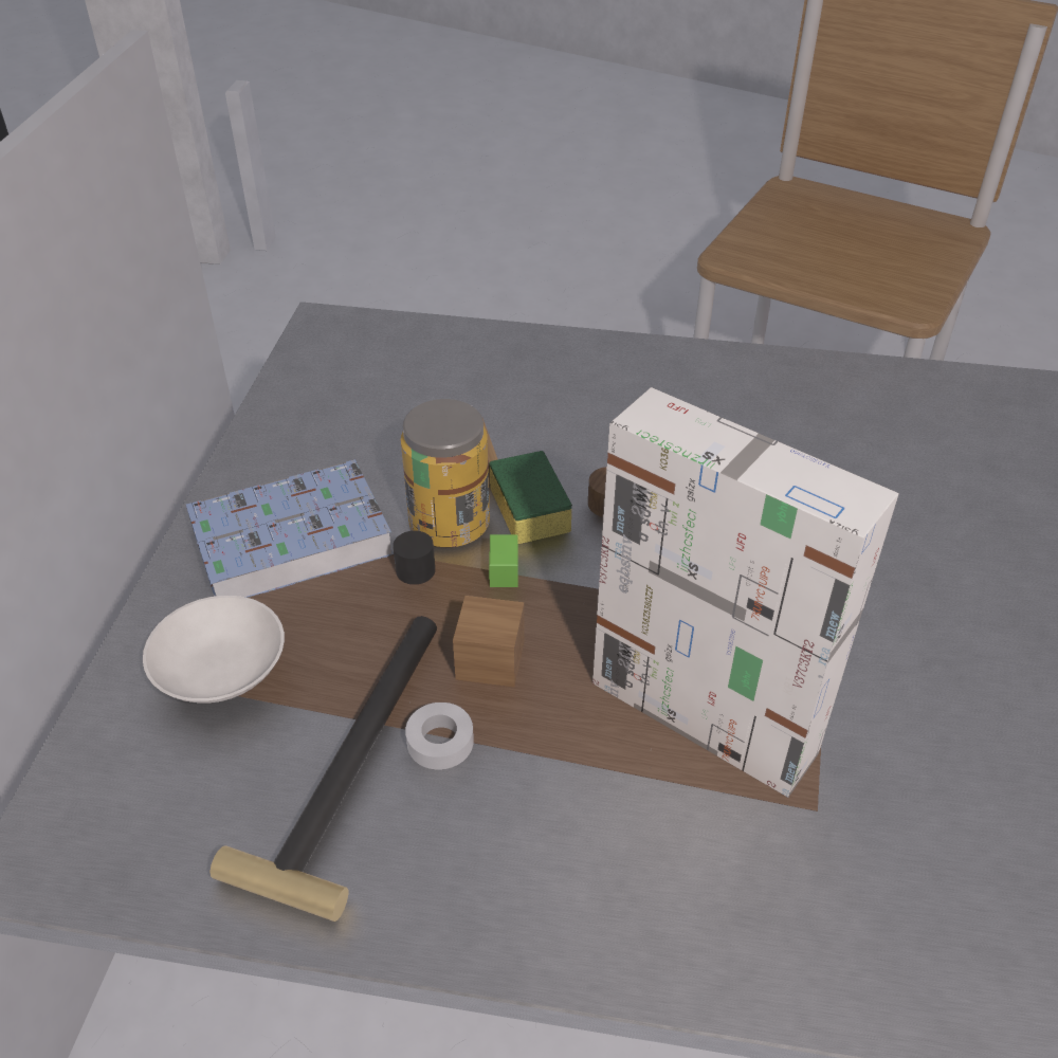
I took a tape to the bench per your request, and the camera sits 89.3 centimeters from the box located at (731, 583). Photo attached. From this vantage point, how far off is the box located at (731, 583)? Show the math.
Depth = 89.3 cm (as stated)
So the depth is 89.3 cm.
